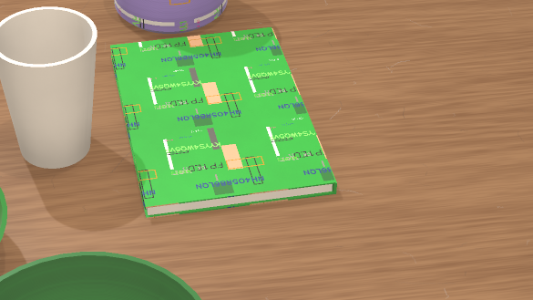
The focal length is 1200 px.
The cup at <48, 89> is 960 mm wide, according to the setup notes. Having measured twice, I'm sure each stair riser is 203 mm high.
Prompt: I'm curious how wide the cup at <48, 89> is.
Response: That 960 mm doesn't fit this picture. I'd estimate 58 mm.

